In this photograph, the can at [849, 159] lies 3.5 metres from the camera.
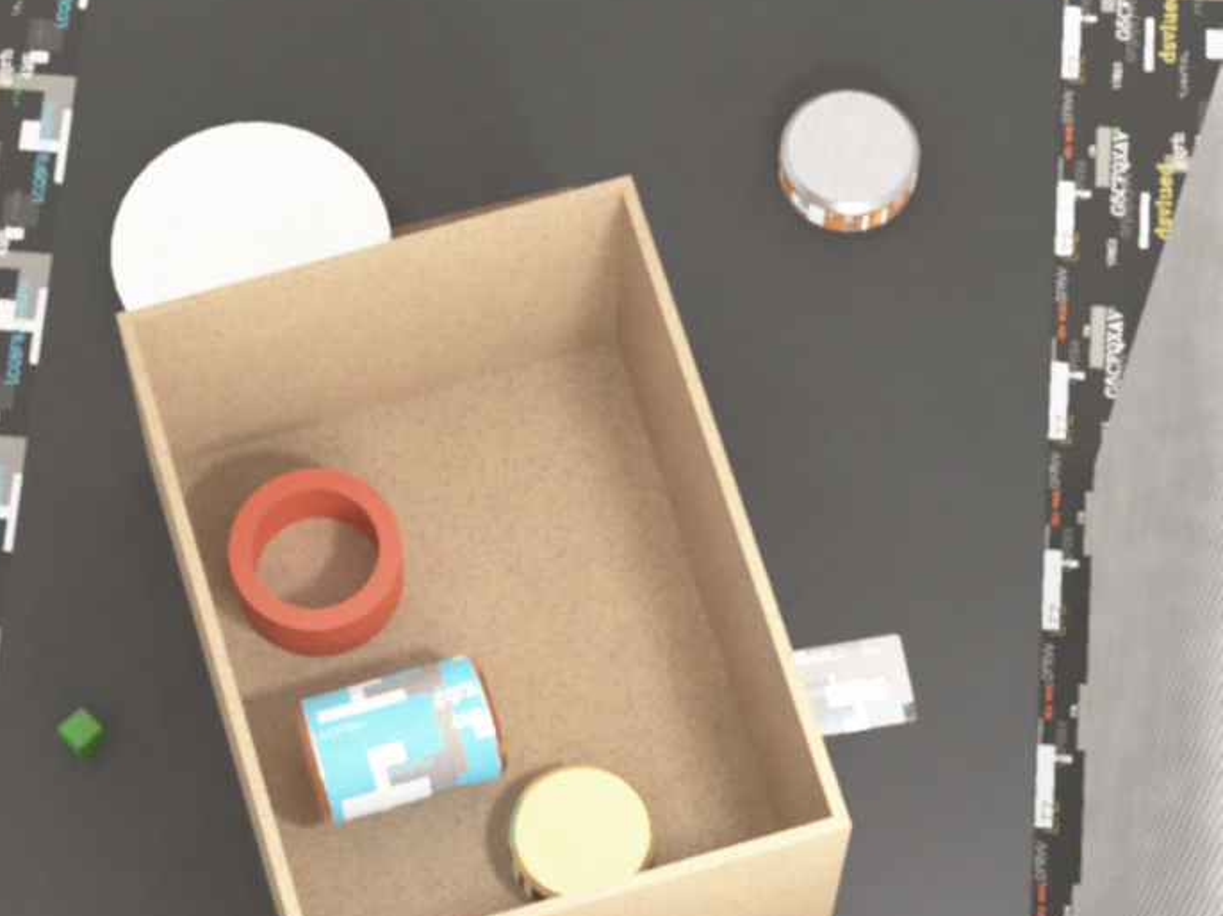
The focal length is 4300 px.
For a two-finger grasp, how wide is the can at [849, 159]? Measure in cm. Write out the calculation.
Depth = 350.0 cm (given)
Endpoints: (779, 160), (917, 160)
Apparent span = 917 - 779 = 138 px
True span = depth * apparent span / focal length = 350.0 * 138 / 4300 = 11.2 cm
